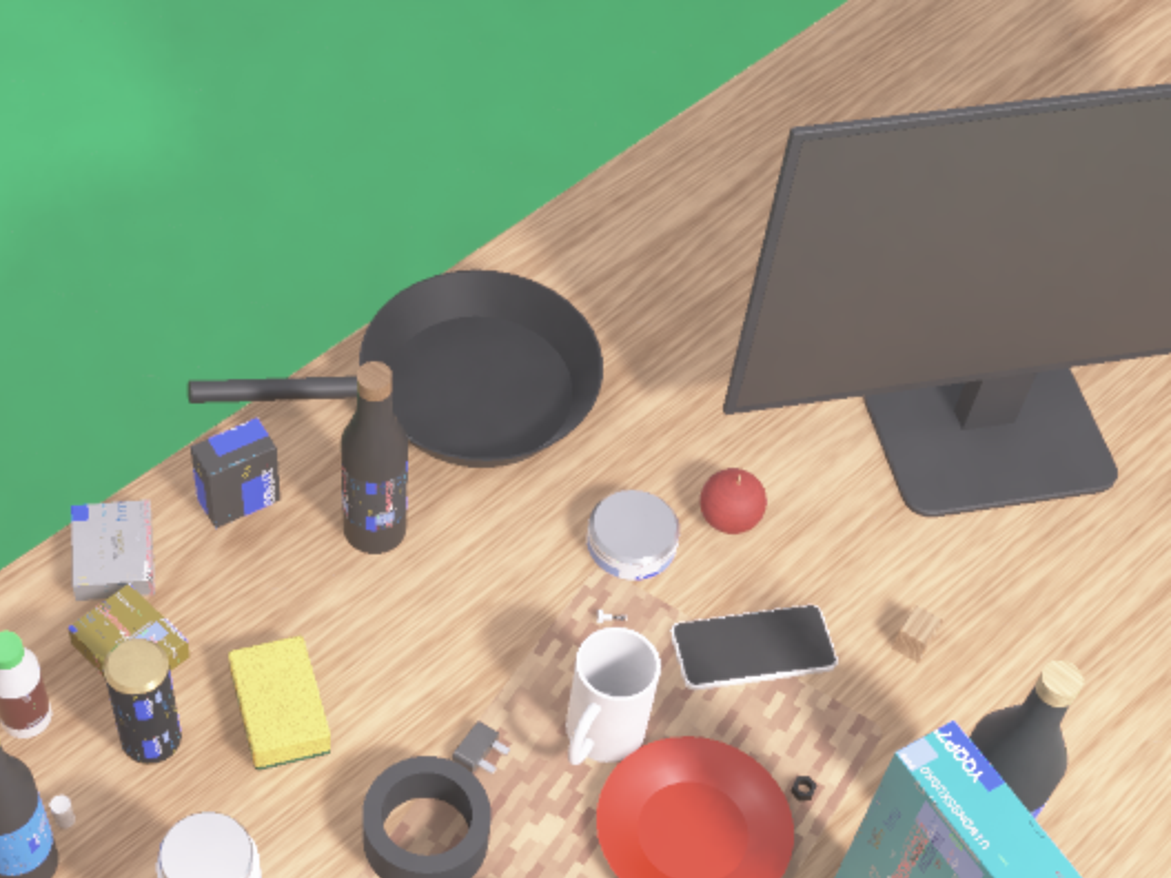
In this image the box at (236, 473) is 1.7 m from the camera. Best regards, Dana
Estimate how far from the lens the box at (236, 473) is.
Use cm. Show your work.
Distance = 170.0 cm (as stated)
No estimate is needed, so the answer is 170.0 cm.
